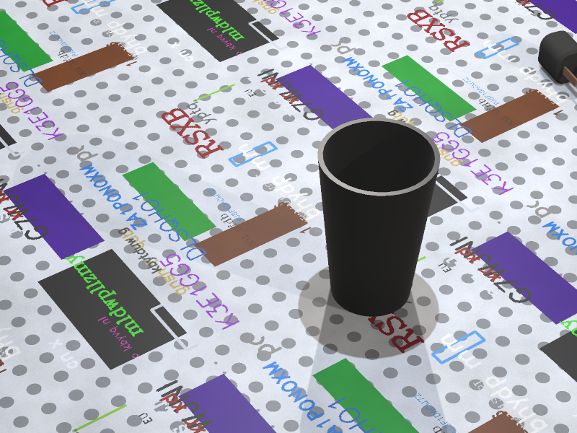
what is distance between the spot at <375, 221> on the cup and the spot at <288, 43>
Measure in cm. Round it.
30 cm or so.

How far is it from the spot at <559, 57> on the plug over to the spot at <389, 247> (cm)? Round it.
27 cm

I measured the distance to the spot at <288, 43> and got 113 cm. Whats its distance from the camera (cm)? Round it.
113 cm from the camera.

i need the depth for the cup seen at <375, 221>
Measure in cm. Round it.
The depth is 86 cm.

